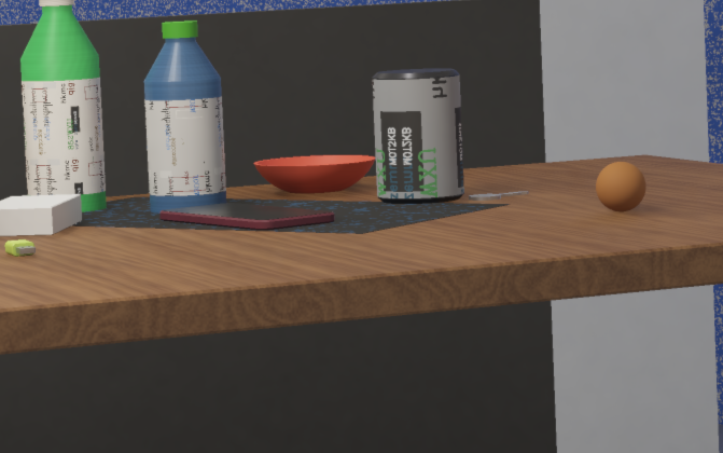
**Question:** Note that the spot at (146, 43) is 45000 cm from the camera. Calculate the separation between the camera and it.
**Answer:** I think there's been a mix-up: it looks like 300 cm, not 45000 cm.

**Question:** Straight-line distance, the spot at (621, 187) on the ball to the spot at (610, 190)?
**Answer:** about 1 cm

